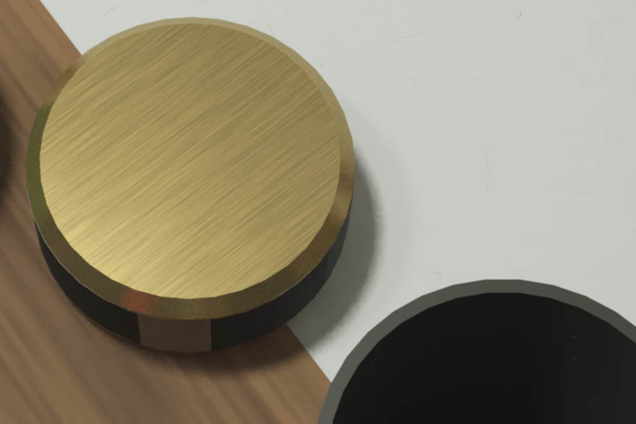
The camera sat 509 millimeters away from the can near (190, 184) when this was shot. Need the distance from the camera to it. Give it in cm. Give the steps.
Depth = 50.9 cm (as stated)
So the depth is 50.9 cm.
